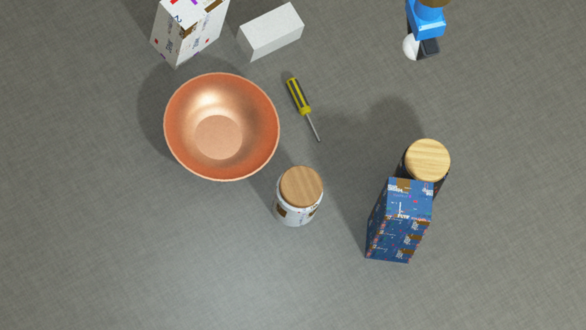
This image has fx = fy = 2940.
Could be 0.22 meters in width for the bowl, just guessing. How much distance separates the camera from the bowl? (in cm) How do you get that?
Real span: about 18.7 cm
Endpoints: (169, 100), (273, 153)
Span in pixels = sqrt((273 - 169)^2 + (153 - 100)^2) = 117 px
Distance = focal length * real span / span in pixels = 2940 * 18.7 / 117 = 469.9 cm
